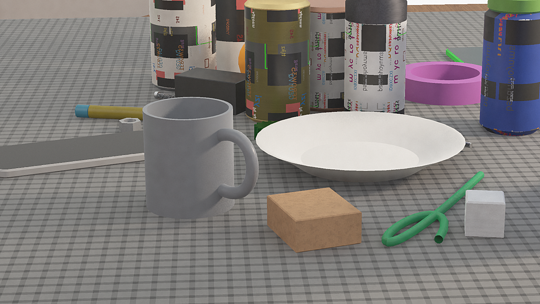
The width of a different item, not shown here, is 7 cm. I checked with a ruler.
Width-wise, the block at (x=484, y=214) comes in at 2.9 cm.
